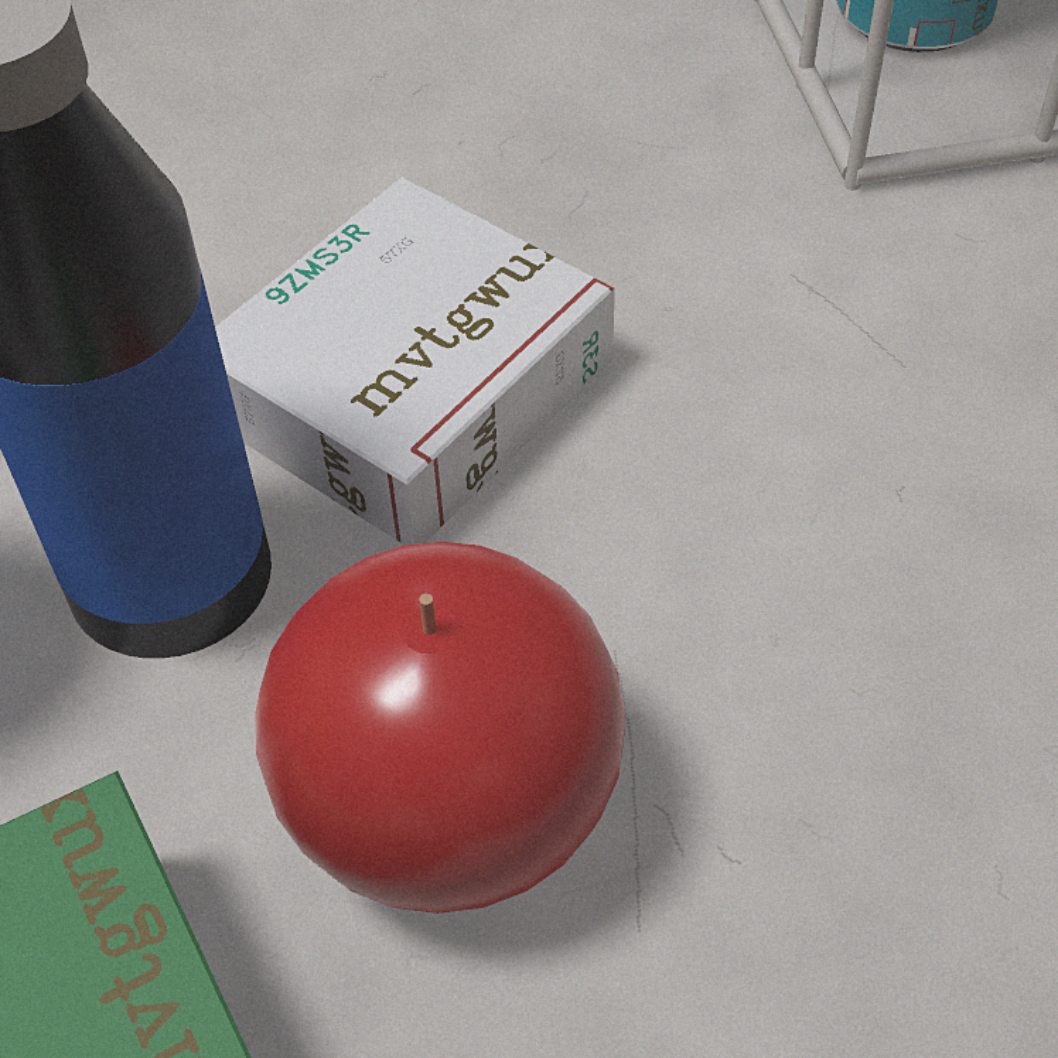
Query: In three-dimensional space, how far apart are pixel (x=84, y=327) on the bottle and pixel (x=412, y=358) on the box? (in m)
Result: 0.12
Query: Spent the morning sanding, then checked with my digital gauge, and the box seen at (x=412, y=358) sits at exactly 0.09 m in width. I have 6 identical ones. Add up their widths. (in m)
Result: 0.54
